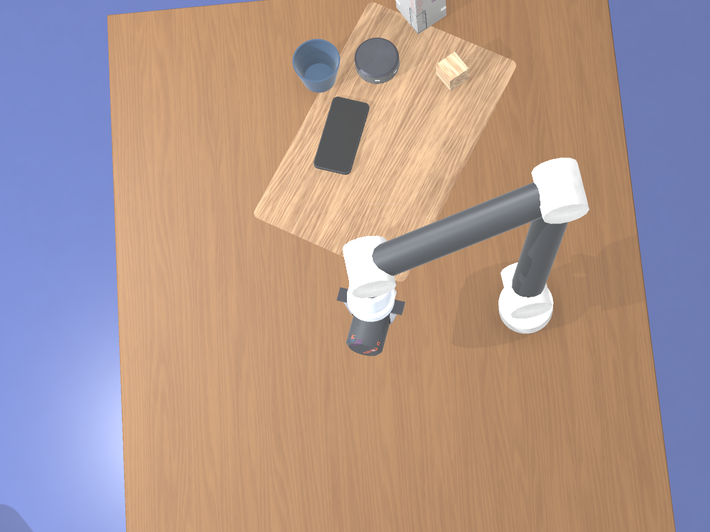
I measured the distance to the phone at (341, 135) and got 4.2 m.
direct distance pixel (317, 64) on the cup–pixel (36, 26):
1.13 m
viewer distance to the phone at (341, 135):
4.2 m
